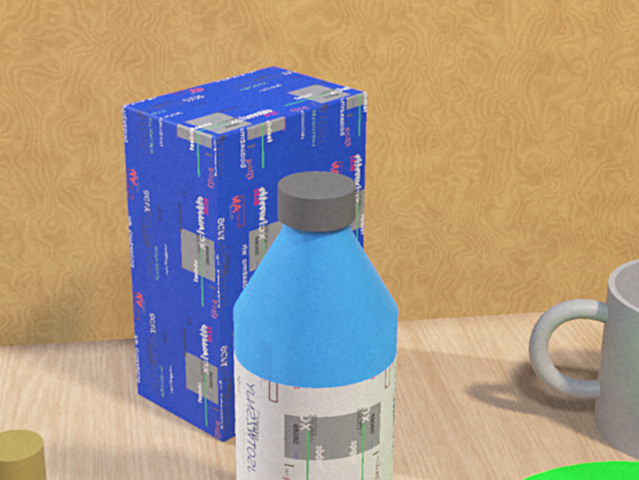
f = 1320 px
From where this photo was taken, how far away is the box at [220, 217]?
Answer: 0.612 meters
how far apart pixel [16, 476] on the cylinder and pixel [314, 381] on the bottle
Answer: 0.166 meters
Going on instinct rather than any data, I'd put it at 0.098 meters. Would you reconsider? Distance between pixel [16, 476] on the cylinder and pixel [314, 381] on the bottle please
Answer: 0.166 meters
